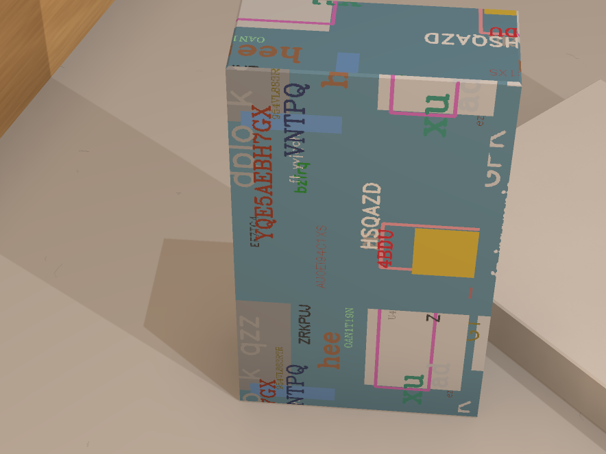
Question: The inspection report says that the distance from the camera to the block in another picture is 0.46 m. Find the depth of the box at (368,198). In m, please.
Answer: 0.471 m.

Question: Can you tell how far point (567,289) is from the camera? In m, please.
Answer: 0.561 m.

